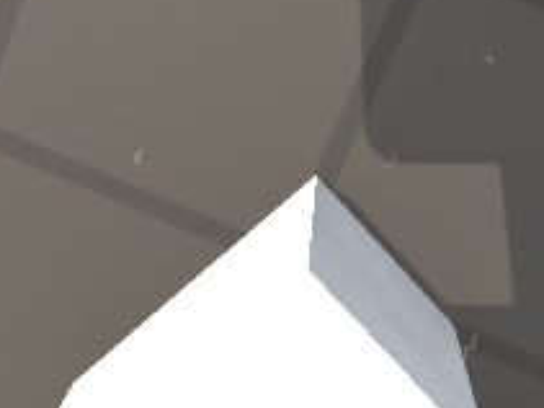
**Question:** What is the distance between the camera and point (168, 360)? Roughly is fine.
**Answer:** 0.11 meters.

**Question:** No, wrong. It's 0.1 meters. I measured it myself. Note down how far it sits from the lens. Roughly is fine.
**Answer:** 0.1 meters.

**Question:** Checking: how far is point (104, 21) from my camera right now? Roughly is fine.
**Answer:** 0.12 meters.

